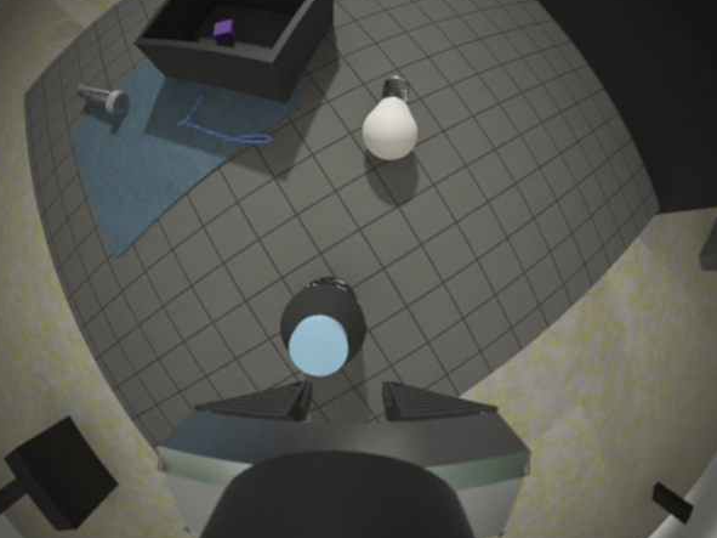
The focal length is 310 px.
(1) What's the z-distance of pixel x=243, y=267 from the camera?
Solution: 0.291 m
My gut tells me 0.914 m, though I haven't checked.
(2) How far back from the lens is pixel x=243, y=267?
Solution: 0.291 m
